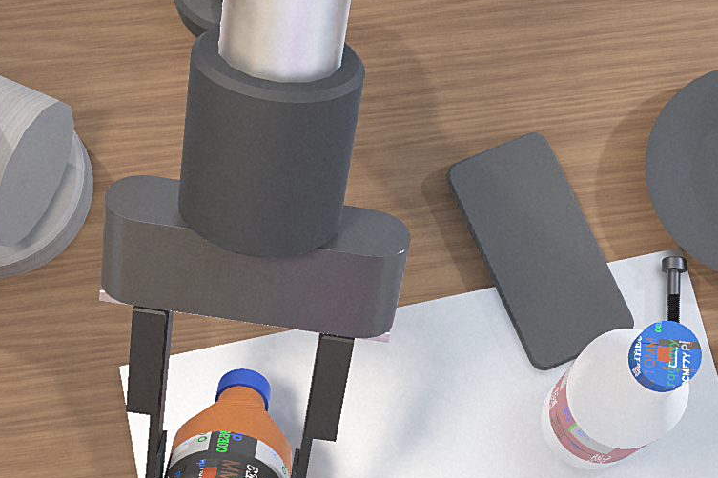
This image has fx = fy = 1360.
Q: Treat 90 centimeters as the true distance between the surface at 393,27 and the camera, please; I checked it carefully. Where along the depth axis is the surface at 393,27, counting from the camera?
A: 90 centimeters
